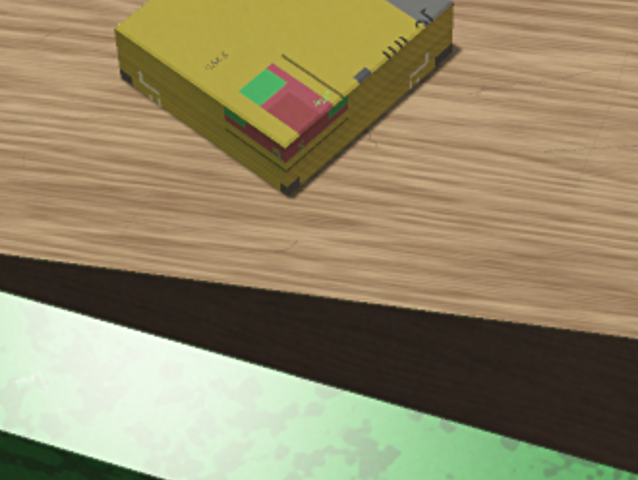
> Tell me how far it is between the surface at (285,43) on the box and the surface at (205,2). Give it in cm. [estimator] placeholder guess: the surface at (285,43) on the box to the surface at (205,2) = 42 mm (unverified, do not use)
Approx. 3.1 cm.
